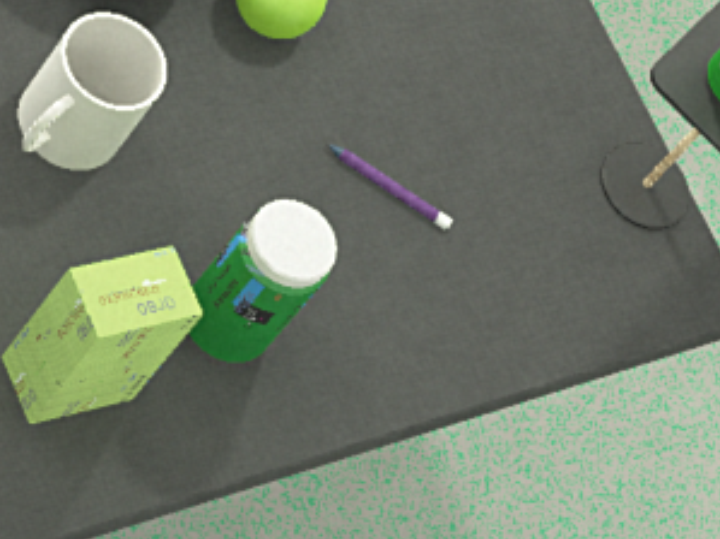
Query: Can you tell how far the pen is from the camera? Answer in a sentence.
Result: The camera is 3.69 metres from the pen.
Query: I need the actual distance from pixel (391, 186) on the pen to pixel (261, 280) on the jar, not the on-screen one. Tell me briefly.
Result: About 0.28 metres, straight-line.
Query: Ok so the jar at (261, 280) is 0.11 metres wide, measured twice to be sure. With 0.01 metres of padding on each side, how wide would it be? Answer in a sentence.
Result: That comes to 0.13 metres.
